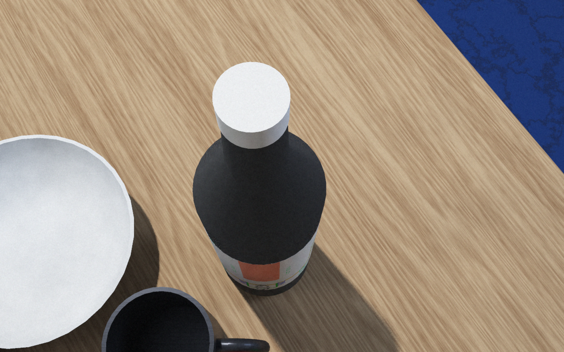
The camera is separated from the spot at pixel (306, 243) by 0.358 m.
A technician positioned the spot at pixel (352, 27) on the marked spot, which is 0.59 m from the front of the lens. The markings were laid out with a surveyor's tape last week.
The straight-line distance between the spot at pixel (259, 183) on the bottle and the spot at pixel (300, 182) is 0.03 m.
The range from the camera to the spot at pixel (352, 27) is 0.59 m.
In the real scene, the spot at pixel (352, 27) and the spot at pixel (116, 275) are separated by 0.325 m, point to point.
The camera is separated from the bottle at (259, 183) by 0.282 m.
